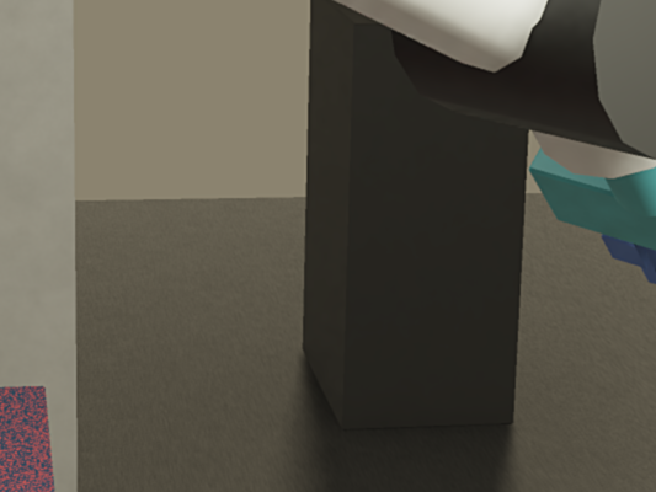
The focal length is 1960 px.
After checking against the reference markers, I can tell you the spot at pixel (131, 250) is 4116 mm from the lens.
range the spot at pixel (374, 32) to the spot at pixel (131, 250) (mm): 1305
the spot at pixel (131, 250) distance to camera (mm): 4116
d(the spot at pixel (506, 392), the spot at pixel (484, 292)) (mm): 176
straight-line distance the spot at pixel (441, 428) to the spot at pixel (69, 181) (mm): 1135
